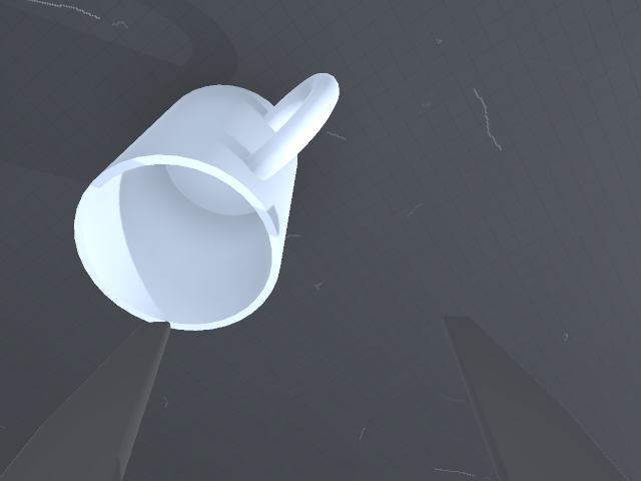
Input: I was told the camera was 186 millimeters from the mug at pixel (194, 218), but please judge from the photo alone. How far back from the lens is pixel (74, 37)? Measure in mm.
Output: 217 millimeters
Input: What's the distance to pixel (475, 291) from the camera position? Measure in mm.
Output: 284 millimeters
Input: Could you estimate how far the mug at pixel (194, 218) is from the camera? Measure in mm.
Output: 244 millimeters
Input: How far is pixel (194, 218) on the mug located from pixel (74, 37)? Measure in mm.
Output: 97 millimeters
